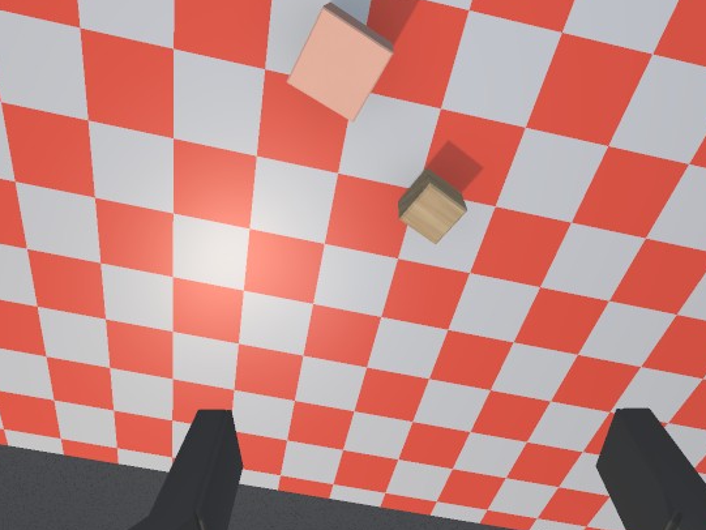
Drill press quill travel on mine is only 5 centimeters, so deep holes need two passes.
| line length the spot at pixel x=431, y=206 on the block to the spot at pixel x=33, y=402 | 36.4 centimeters. |
